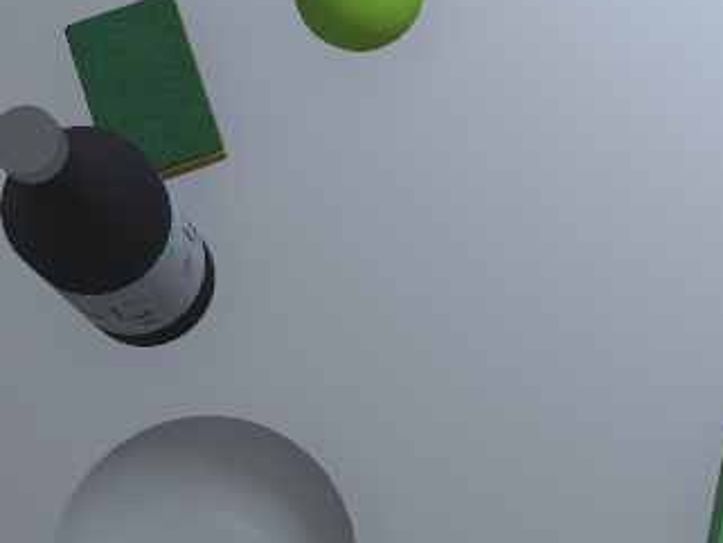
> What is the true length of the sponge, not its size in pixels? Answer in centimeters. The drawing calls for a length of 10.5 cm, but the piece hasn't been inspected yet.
10.4
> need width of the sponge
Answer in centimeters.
6.3
